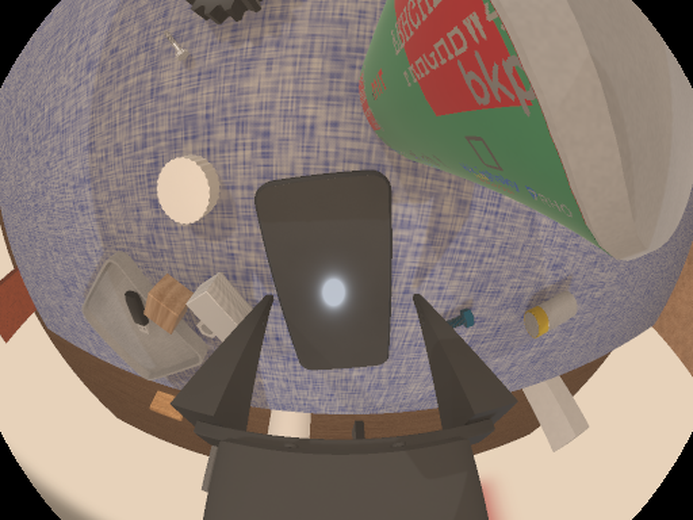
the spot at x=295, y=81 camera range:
0.092 meters
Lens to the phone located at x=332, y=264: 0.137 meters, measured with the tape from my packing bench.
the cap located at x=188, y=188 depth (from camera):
0.107 meters
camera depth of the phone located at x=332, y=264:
0.137 meters
